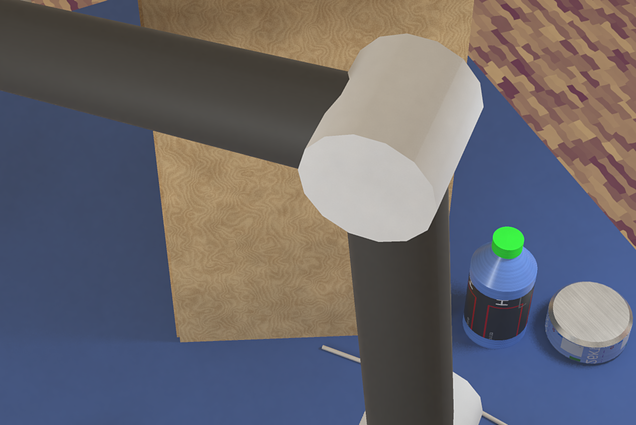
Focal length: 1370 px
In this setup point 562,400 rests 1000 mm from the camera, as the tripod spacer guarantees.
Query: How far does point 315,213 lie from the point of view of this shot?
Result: 934 mm
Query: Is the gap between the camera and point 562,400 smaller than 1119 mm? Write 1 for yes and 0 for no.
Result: 1
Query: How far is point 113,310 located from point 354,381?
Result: 195 mm
